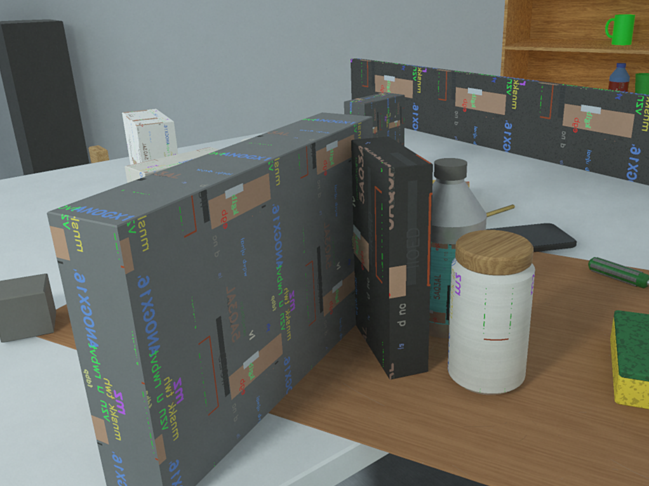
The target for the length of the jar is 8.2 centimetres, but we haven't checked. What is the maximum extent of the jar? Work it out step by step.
Distance ~ 50.7 cm
Edges: (481, 393), (496, 230)
Size in pixels = sqrt((496 - 481)**2 + (393 - 230)**2) = 164 px
Focal length ~ 630 px
Physical size = distance * size in pixels / focal length = 50.7 * 164 / 630 = 13.2 cm
